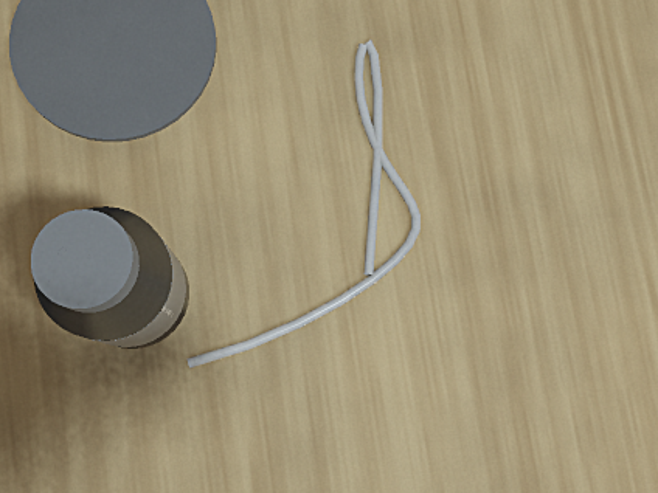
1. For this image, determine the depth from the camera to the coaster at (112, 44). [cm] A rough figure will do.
38cm
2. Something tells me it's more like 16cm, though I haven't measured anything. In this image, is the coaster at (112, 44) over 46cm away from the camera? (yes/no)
no
